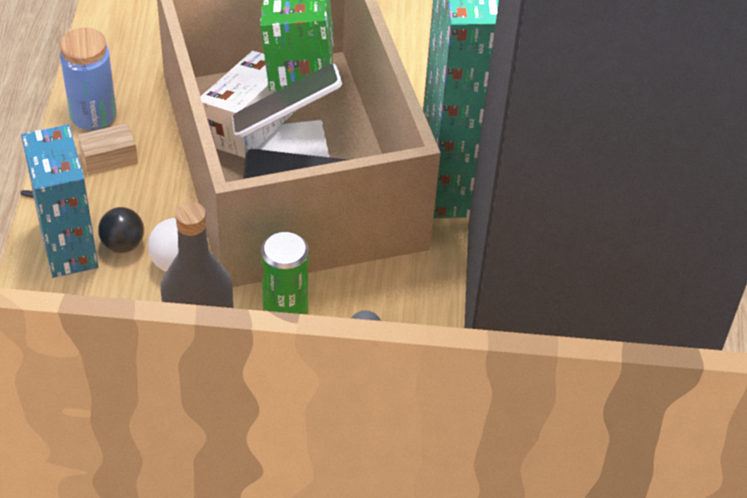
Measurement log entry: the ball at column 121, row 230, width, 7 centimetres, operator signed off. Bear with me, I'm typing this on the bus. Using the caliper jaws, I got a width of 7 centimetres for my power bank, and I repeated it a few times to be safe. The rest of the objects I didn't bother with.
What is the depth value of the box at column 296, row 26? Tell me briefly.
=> The distance from the camera to the box at column 296, row 26 is 228 centimetres.
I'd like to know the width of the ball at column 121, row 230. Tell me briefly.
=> The physical width of the ball at column 121, row 230 comes out to 7 centimetres.
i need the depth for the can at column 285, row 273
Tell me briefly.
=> The can at column 285, row 273 has a depth from the camera of 212 centimetres.
